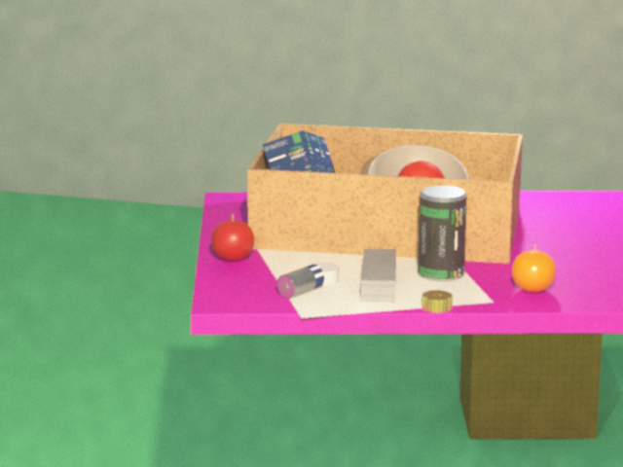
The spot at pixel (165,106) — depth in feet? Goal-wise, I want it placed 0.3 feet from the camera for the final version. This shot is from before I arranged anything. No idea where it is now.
18.8
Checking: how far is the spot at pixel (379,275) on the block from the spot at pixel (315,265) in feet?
0.3
